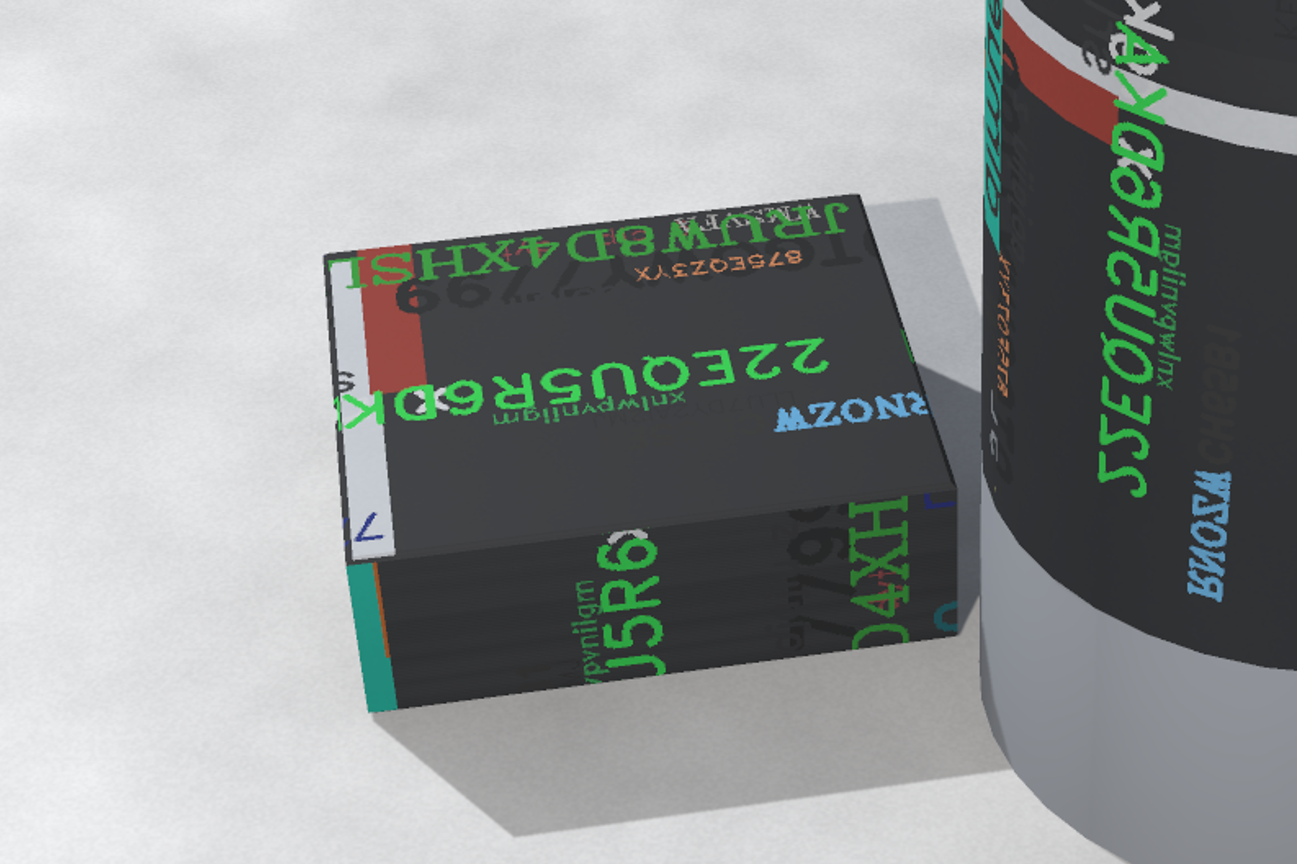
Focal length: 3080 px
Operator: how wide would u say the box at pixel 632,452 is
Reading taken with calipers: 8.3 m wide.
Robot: It looks closer to 8.3 cm, so I'd double-check that 8.3 m.
